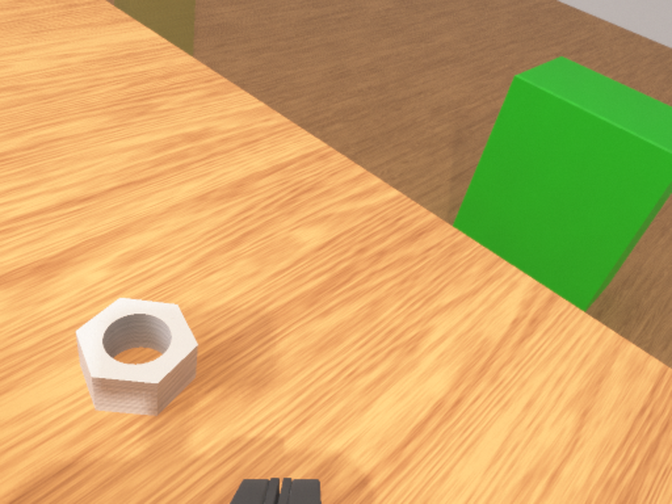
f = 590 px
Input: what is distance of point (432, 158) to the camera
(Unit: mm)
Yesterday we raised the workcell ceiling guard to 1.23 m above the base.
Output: 2163 millimeters
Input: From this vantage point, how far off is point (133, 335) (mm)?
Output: 237 millimeters
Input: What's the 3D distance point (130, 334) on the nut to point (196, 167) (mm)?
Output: 137 millimeters
